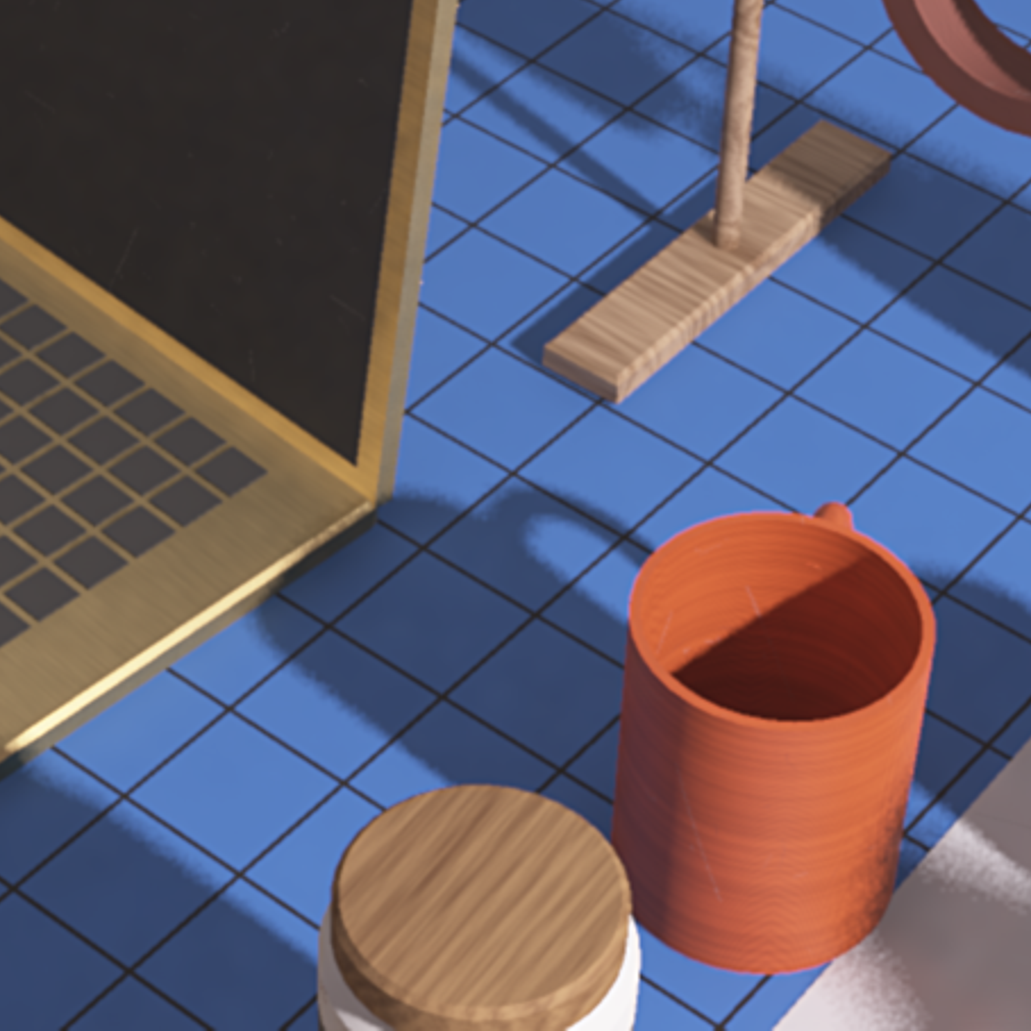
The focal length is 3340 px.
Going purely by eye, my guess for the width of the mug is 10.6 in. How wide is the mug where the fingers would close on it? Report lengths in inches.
3 in
